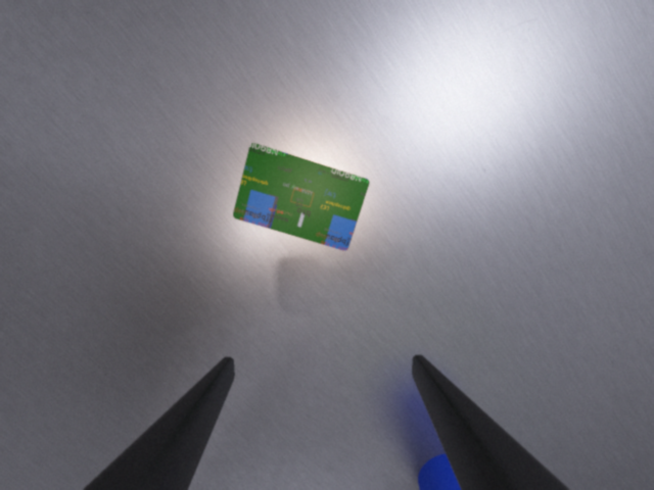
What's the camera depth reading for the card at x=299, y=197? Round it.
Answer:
About 0.21 meters.
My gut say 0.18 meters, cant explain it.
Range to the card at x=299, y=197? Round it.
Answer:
About 0.21 meters.
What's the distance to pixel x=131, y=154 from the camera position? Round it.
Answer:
About 0.2 meters.
